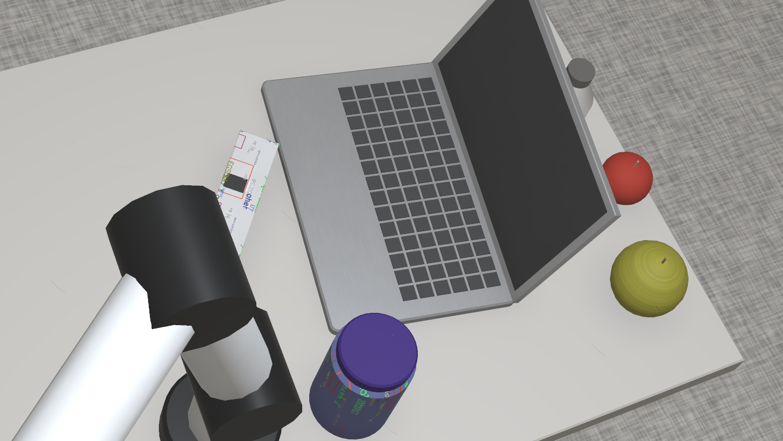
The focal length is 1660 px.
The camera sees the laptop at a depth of 181cm.
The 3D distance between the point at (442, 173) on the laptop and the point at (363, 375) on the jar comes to 34cm.
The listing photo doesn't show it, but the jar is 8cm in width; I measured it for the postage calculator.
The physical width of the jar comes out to 8cm.
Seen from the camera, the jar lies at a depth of 153cm.
